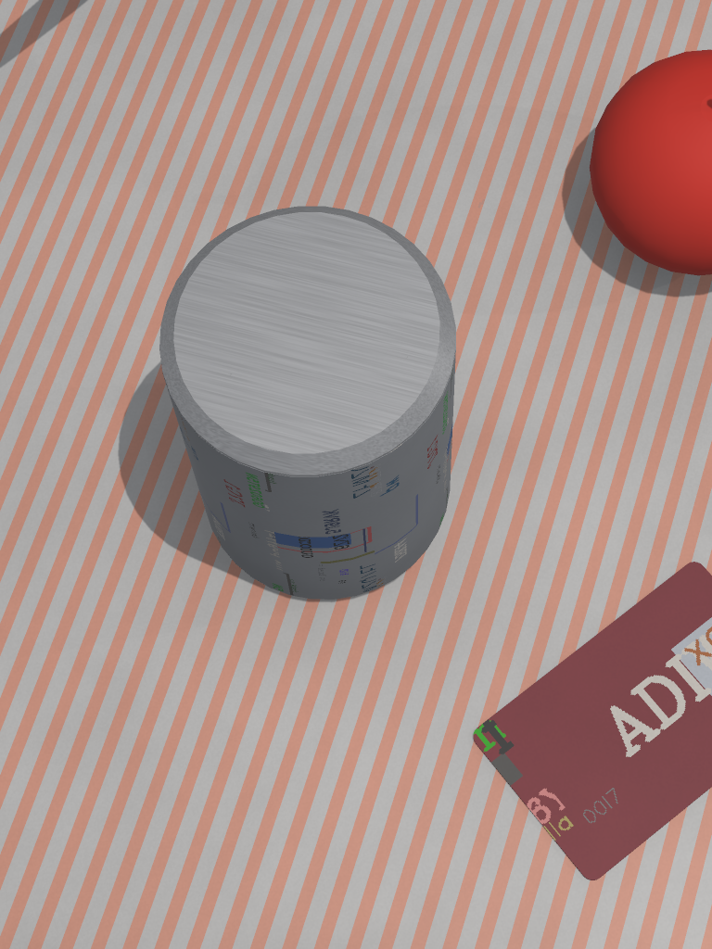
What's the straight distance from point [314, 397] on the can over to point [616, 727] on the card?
5.8 inches.
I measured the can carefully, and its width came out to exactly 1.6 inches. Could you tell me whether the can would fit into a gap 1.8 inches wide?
Yes.
